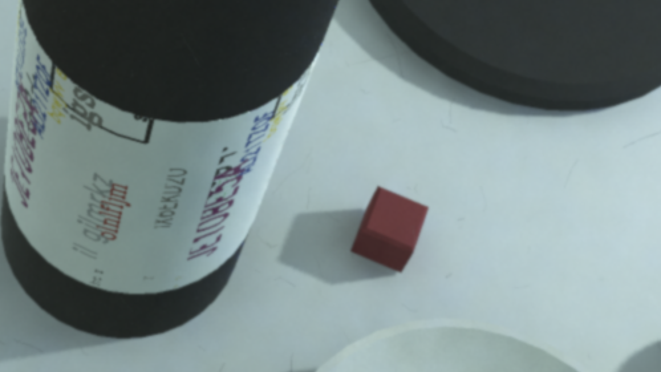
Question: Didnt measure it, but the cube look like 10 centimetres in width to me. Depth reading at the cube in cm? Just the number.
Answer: 56

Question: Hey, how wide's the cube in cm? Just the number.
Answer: 2.1

